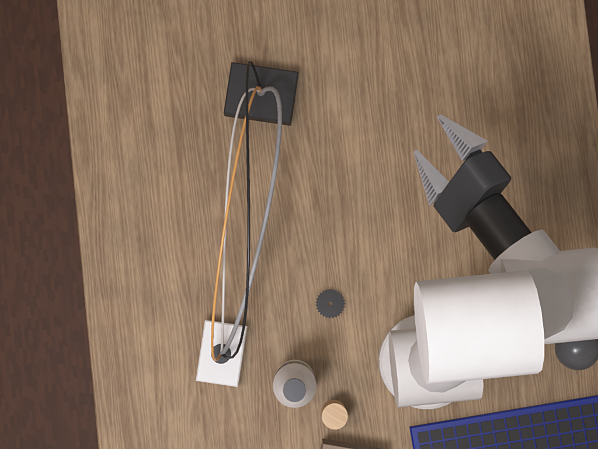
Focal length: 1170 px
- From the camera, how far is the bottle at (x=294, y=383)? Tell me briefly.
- Roughly 152 cm.
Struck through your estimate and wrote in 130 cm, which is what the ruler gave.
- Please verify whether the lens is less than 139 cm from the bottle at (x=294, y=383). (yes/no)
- Yes.
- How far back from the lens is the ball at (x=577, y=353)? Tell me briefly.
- 144 cm from the camera.
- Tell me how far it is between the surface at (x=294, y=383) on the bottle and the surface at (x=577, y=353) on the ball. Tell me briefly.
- 38 cm
